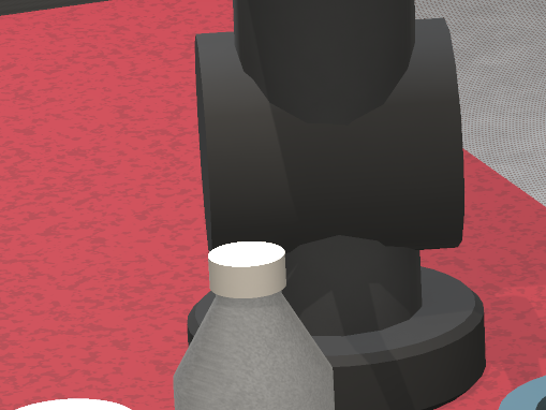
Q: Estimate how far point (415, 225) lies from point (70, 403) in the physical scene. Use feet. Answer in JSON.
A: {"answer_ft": 1.2}
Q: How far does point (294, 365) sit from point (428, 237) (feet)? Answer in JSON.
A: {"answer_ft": 1}
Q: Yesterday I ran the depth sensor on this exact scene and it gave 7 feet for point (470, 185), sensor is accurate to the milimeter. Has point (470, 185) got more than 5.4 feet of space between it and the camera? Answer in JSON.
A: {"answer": true}
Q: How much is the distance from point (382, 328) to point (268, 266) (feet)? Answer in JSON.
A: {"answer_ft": 1}
